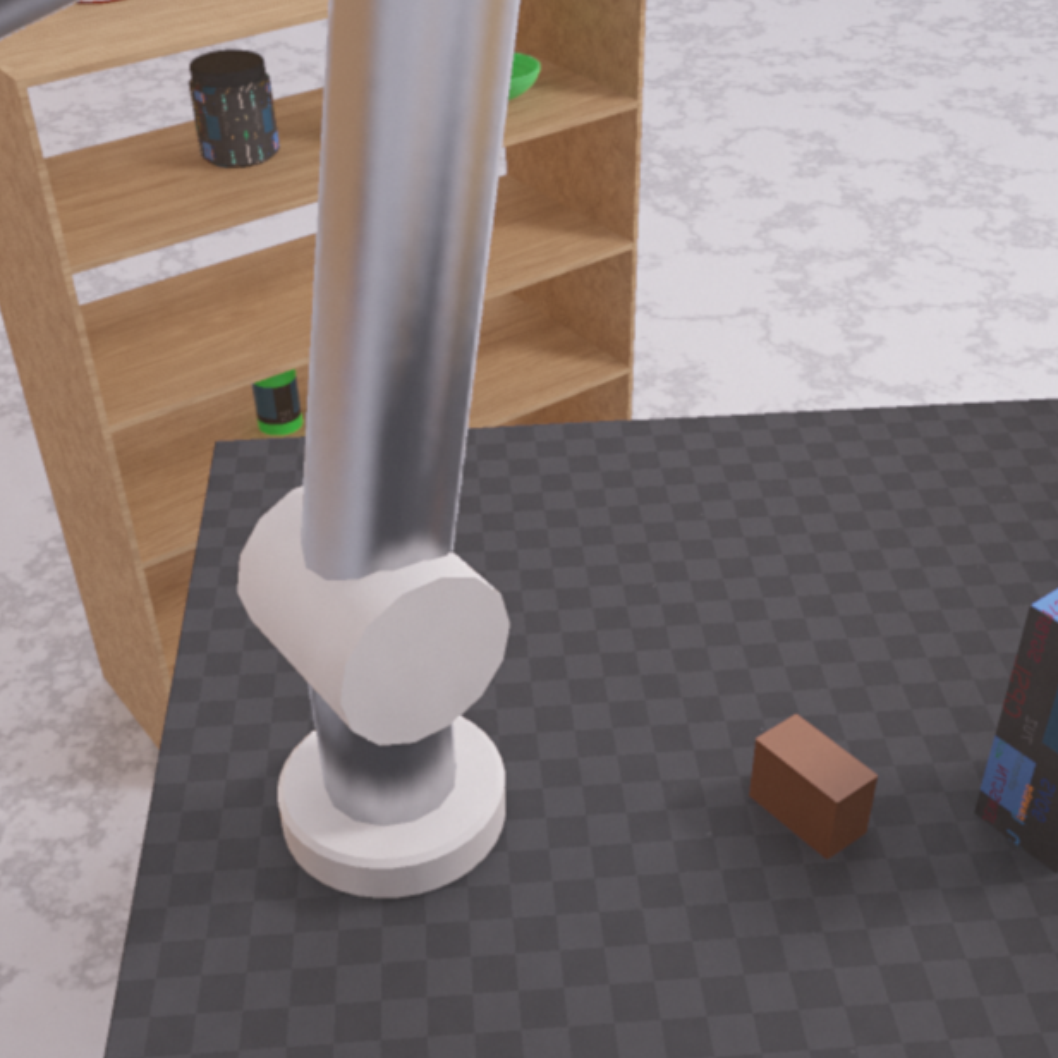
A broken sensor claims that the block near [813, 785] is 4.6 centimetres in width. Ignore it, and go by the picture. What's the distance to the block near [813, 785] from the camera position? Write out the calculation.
Real size ≈ 6.0 cm
Edges: (782, 821), (841, 749)
Size in pixels = √((841 - 782)² + (821 - 749)²) = 93 px
Focal length ≈ 1420 px
Depth = focal length · real size / size in pixels = 1420 · 6.0 / 93 = 91.6 cm
